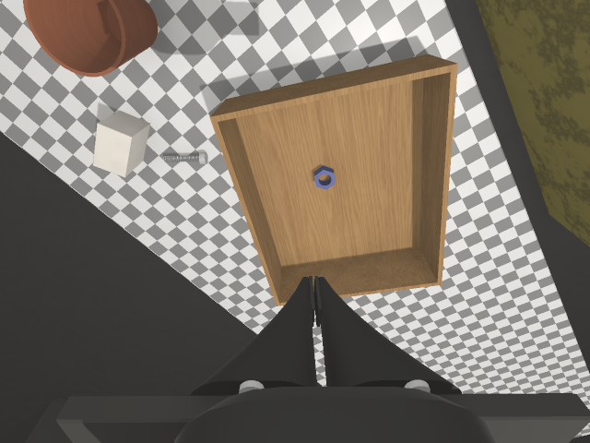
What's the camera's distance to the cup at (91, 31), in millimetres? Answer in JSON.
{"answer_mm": 300}
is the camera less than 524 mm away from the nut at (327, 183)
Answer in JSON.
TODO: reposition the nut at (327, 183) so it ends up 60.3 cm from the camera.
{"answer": true}
